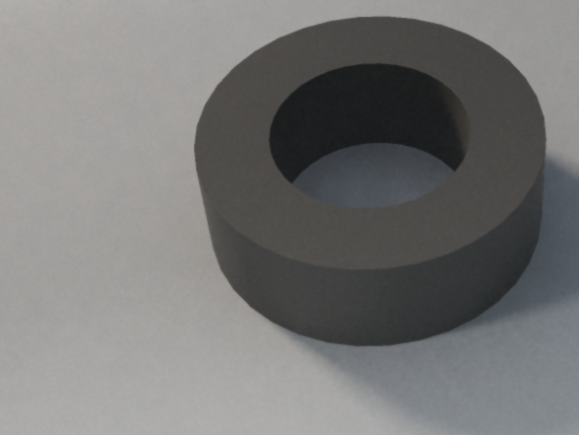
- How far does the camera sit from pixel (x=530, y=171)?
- About 21.2 centimetres.
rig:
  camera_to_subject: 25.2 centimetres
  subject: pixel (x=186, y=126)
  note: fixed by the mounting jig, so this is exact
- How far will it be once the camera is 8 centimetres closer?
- That would be 17.2 centimetres.
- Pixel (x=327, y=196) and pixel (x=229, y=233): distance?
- It comes to 3 centimetres.
